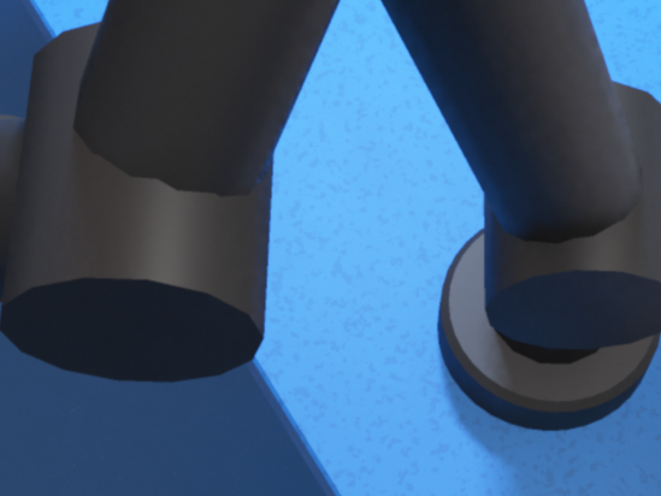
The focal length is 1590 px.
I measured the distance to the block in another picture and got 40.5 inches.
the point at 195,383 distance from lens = 66.2 inches
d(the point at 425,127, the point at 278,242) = 4.2 inches
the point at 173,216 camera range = 18.7 inches
